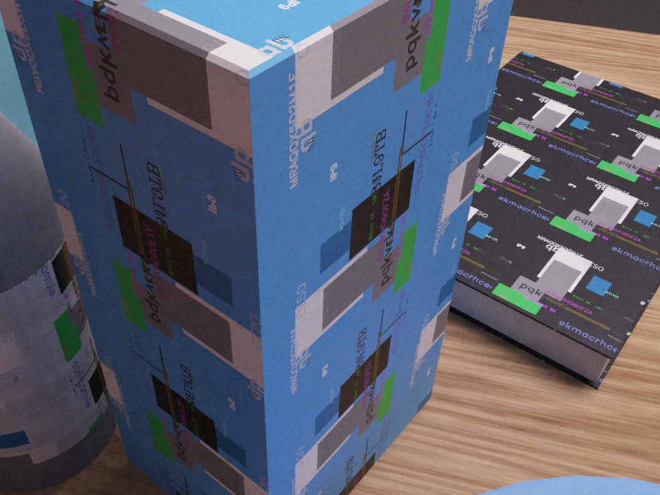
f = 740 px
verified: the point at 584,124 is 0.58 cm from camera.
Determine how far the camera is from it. About 37.5 cm, going by the photo. Is 0.58 cm a typo?
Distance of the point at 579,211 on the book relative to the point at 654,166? 5.6 cm
